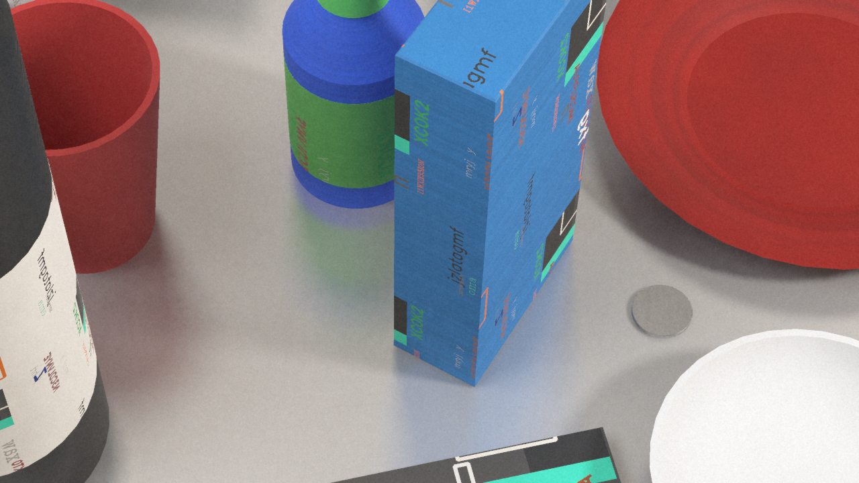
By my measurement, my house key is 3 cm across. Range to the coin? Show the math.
Real size ≈ 2.5 cm
Endpoints: (631, 311), (692, 311)
Size in pixels = 692 - 631 = 61 px
Focal length ≈ 1920 px
Distance from the camera = focal length × real size / size in pixels = 1920 × 2.5 / 61 = 78.7 cm
